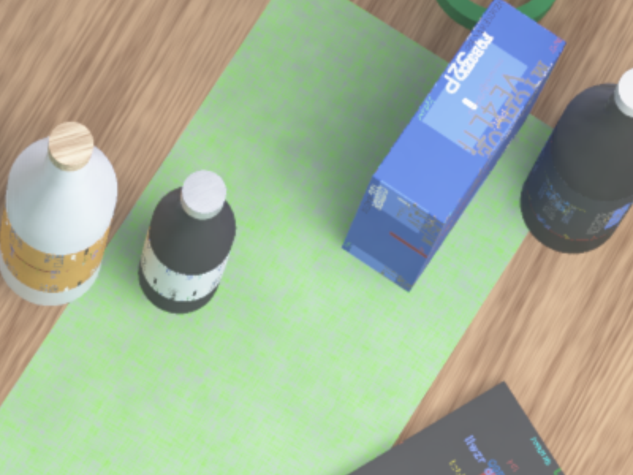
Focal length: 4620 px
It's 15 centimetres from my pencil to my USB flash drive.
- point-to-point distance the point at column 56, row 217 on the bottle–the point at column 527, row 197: 40 centimetres.
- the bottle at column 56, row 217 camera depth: 315 centimetres.
